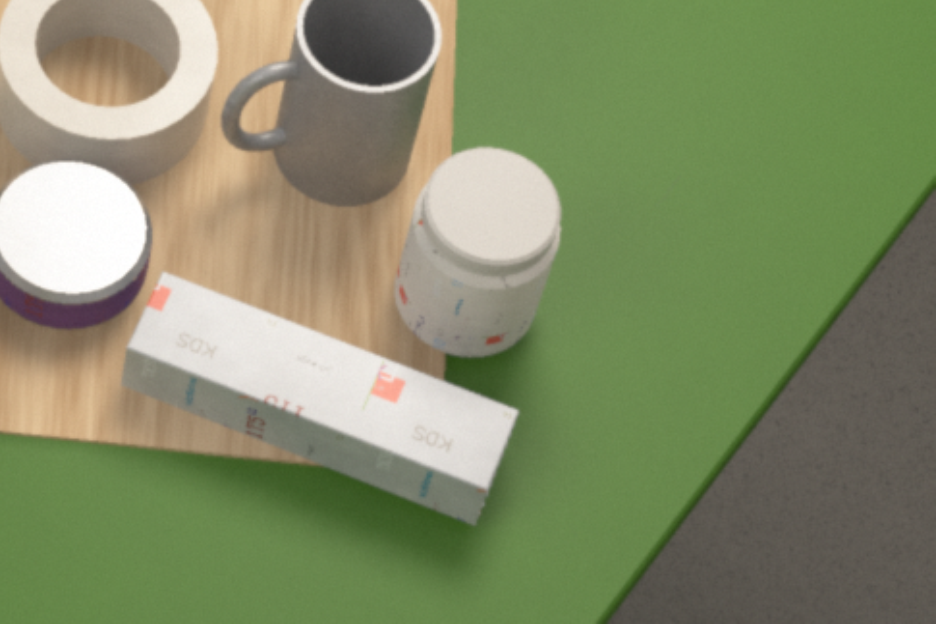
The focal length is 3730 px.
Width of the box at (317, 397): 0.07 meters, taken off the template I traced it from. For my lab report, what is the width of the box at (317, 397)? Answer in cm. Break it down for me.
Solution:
True span = 7.0 cm, as given
Answer: 7.0 cm
